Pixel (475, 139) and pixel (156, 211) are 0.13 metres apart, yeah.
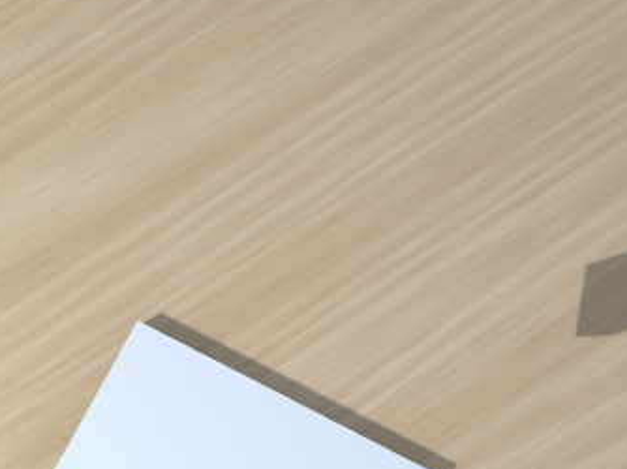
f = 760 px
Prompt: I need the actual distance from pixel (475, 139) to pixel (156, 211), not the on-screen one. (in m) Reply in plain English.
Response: 0.13 metres

